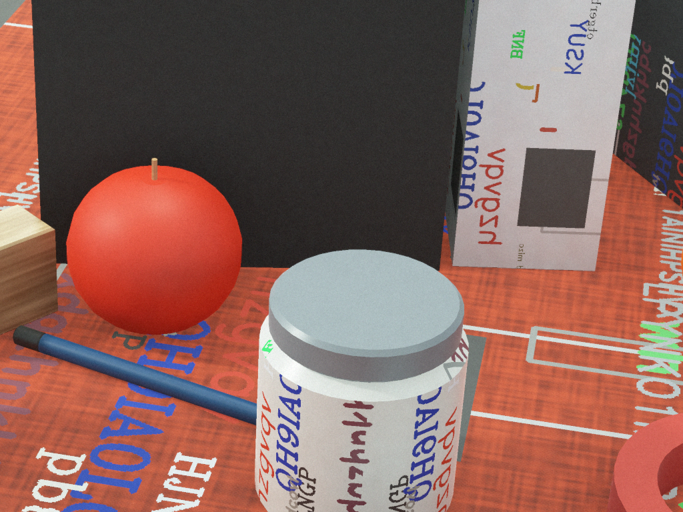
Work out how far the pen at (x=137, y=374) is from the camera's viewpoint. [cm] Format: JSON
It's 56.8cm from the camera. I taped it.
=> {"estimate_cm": 56.8}
